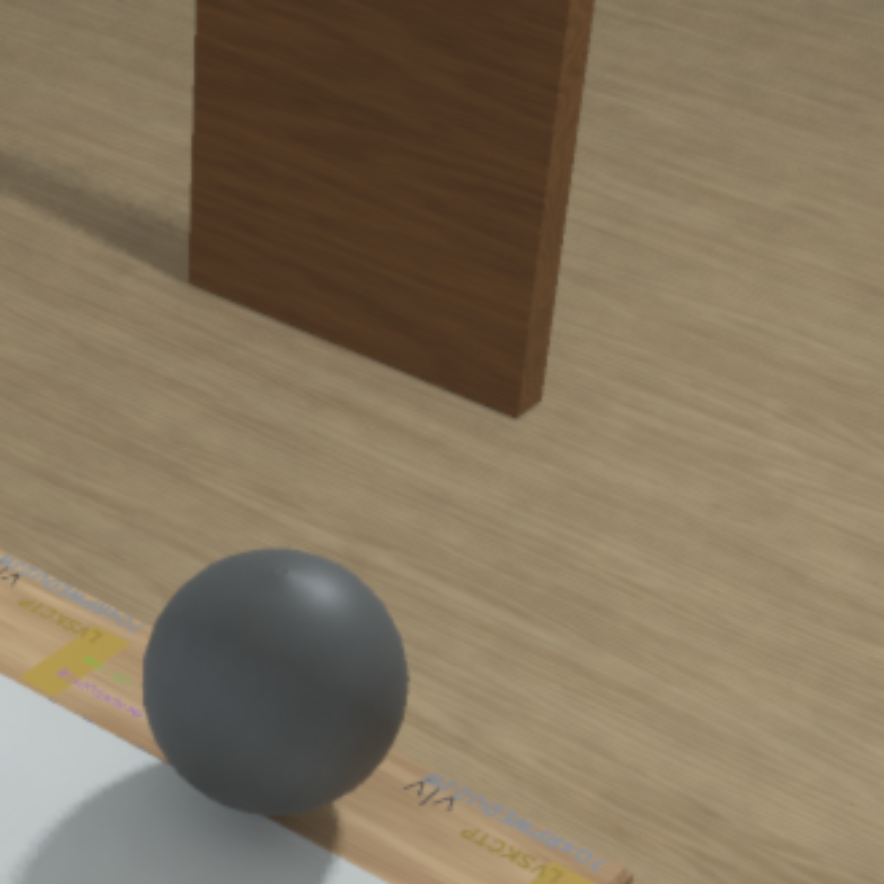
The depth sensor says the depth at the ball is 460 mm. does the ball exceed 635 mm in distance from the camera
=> no
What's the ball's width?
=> 54 mm
